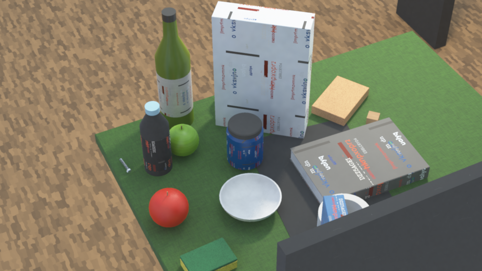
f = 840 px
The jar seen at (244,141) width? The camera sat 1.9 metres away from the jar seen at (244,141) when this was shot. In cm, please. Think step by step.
Distance from the camera = 190.0 cm, as given
Edges: (226, 141), (263, 141)
Span in pixels = 263 - 226 = 37 px
Physical span = distance from the camera * span in pixels / focal length = 190.0 * 37 / 840 = 8.4 cm
